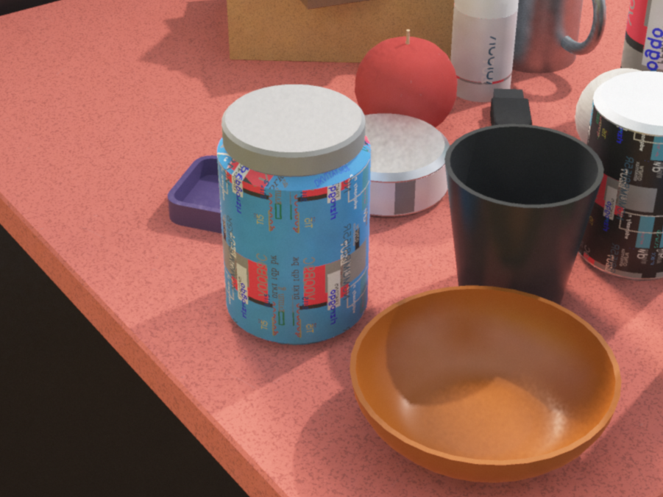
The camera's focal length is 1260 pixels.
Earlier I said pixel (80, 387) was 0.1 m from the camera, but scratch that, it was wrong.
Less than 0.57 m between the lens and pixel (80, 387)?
No
